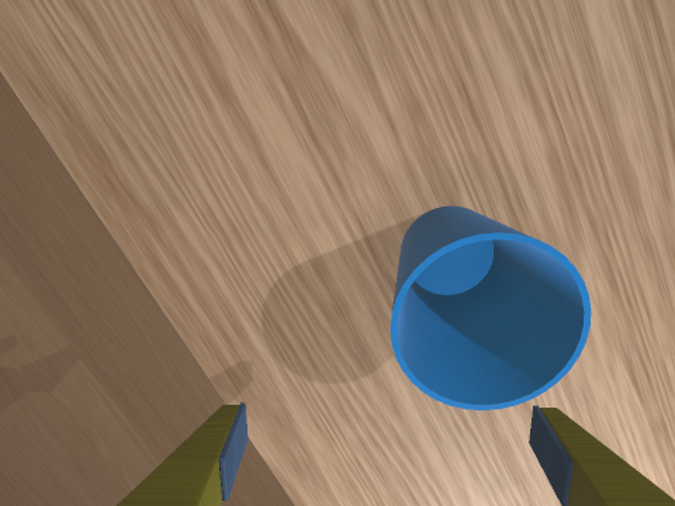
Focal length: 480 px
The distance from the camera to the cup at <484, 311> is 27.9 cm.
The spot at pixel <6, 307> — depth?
Depth: 107.1 cm.

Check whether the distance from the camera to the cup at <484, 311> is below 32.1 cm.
Yes.

